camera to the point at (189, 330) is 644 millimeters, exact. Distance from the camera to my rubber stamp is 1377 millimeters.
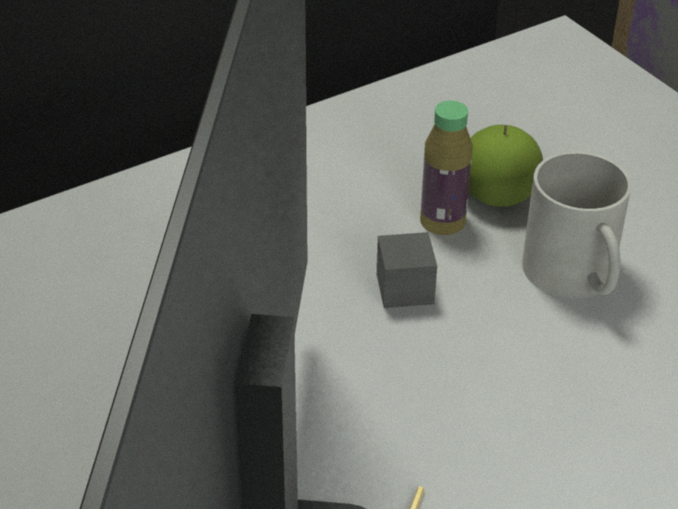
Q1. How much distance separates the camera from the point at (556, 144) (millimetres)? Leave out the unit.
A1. 1544

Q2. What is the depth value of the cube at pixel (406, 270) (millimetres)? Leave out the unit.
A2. 1299

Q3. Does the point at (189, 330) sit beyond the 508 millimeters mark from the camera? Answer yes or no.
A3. Yes

